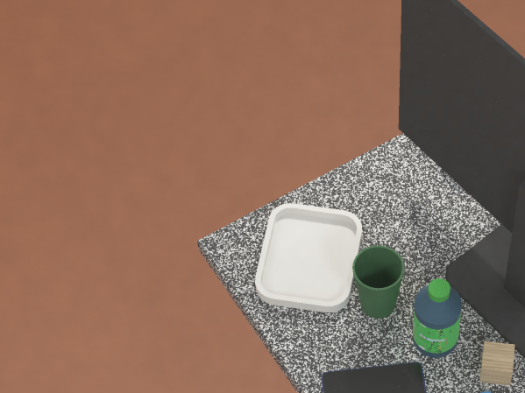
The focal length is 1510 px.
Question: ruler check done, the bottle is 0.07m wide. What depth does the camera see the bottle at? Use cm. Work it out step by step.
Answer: Actual span = 7.0 cm (from the question)
Endpoints: (414, 317), (460, 319)
Apparent span = √((460 - 414)² + (319 - 317)²) = 46 px
Distance = focal length × actual span / apparent span = 1510 × 7.0 / 46 = 229.8 cm
